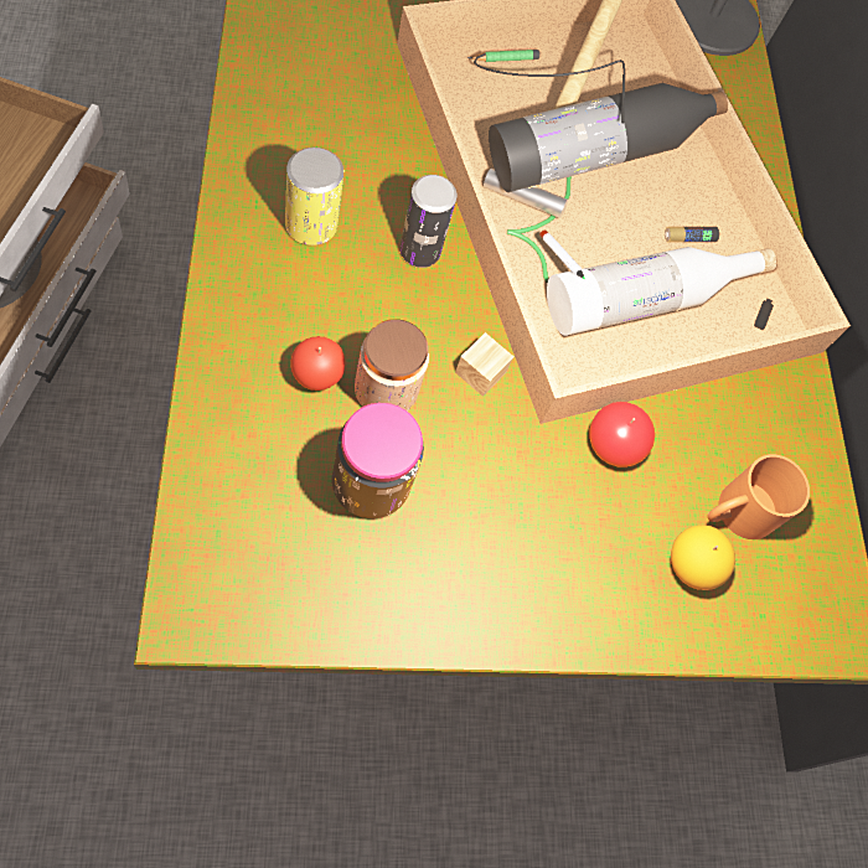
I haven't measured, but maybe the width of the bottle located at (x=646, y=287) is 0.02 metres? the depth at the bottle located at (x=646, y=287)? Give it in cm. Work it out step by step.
Actual size ≈ 7.3 cm
Edge pixels: (655, 253), (668, 311)
Size in pixels = √((668 - 655)² + (311 - 253)²) = 59 px
Focal length ≈ 1060 px
Depth = focal length · actual size / size in pixels = 1060 · 7.3 / 59 = 131.2 cm
